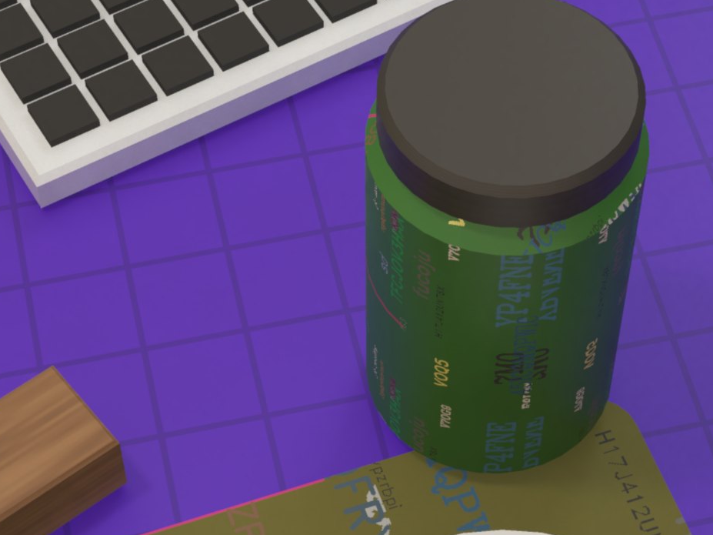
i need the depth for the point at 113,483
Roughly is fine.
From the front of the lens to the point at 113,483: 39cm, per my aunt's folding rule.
39cm.
